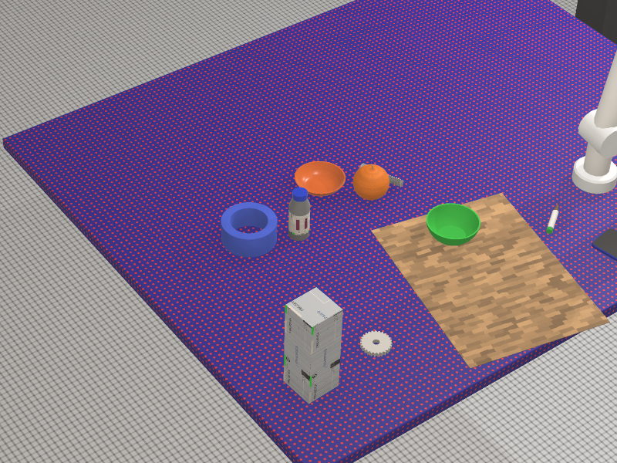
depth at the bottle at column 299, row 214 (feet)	9.7
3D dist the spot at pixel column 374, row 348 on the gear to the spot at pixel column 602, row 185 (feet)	2.2
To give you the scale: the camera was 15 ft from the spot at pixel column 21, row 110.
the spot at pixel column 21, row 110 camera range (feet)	15
